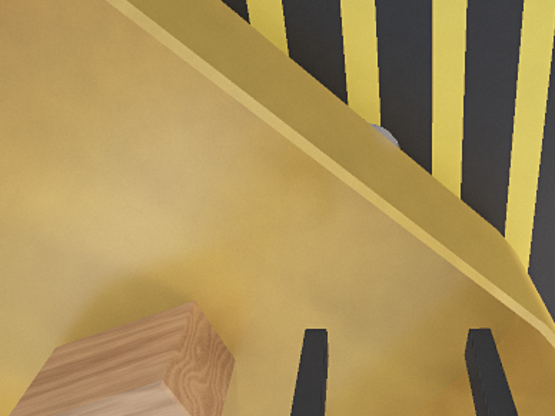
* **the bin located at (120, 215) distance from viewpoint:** 18.5 centimeters.
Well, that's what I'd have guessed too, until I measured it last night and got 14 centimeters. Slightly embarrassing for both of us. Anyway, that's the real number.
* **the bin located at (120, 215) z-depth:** 14 centimeters.
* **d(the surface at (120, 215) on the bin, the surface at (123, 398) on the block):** 4.4 centimeters.
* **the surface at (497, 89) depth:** 11.5 centimeters.
